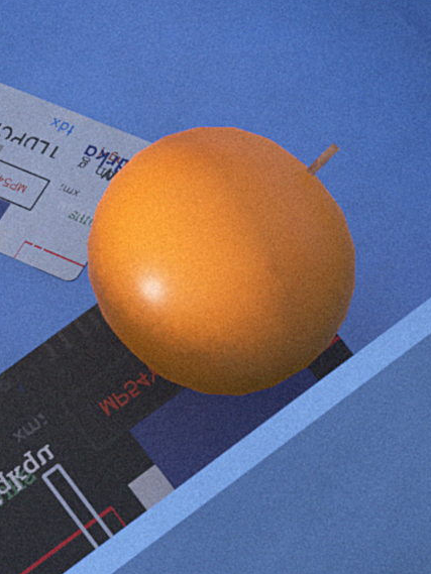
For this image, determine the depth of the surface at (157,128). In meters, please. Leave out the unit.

0.865

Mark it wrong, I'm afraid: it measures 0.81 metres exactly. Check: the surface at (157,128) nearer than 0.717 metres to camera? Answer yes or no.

No.

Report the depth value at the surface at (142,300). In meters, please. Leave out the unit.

0.653

